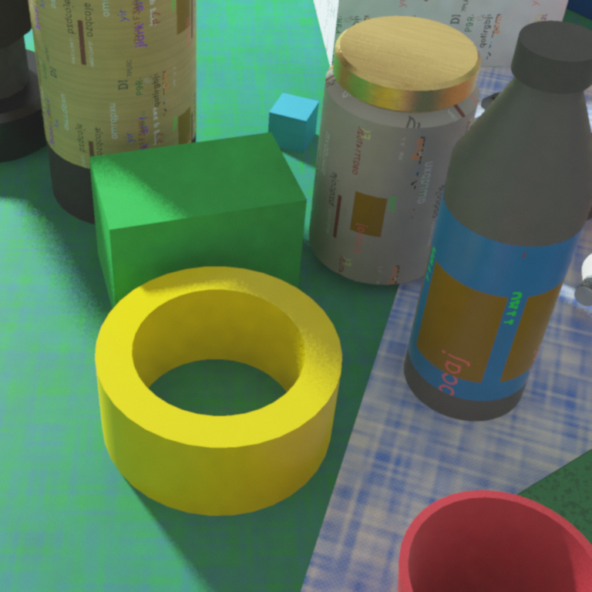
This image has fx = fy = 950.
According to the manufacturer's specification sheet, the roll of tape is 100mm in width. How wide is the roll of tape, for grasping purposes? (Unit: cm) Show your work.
Physical size = 10.0 cm (given)
No estimate is needed, so the answer is 10.0 cm.
